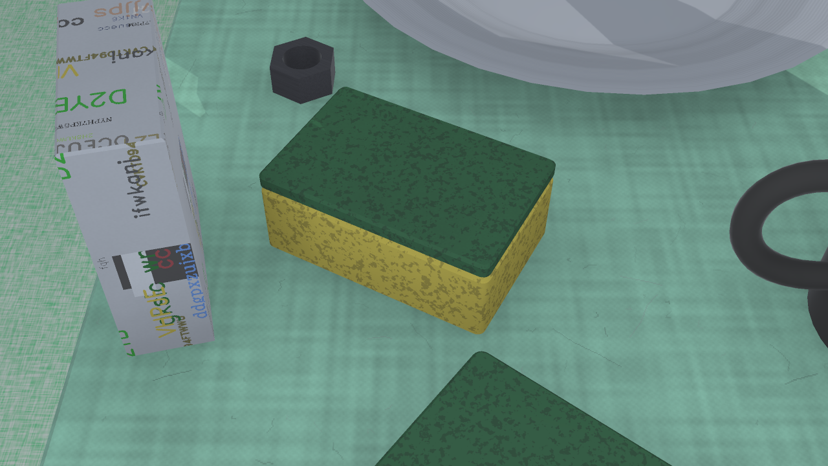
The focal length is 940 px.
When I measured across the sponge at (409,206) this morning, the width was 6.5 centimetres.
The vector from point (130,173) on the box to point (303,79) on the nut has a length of 14.8 centimetres.
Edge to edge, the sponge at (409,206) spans 6.5 centimetres.
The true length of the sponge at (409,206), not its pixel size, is 9.4 centimetres.
